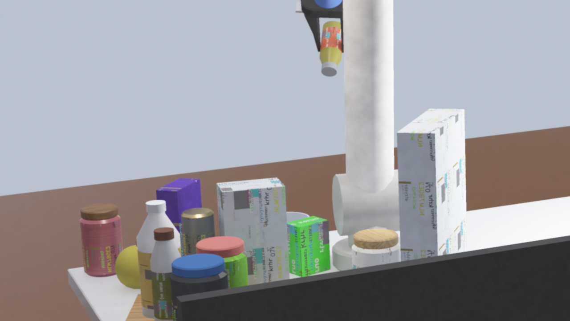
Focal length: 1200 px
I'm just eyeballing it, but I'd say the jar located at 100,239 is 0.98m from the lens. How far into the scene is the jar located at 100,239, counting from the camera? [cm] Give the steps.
Physical size ≈ 12.7 cm
Endpoints: (98, 203), (104, 277)
Size in the image = √((104 − 98)² + (277 − 203)²) = 74 px
Distance from the camera = focal length × physical size ÷ size in the image = 1200 × 12.7 ÷ 74 = 205.9 cm
